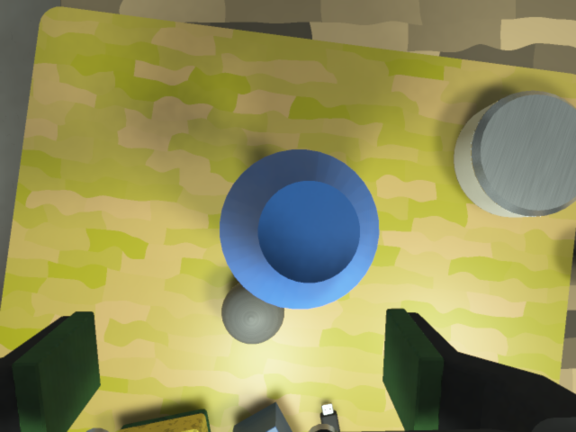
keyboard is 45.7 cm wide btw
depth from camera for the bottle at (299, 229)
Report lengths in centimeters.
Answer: 11.4
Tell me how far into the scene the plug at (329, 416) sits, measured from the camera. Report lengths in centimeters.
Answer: 27.9
